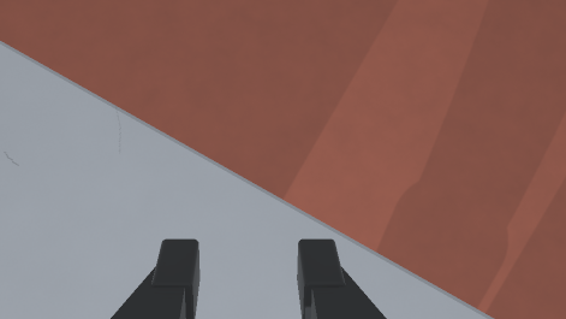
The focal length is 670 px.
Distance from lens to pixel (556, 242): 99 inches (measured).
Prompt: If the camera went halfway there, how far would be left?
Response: 49.5 inches

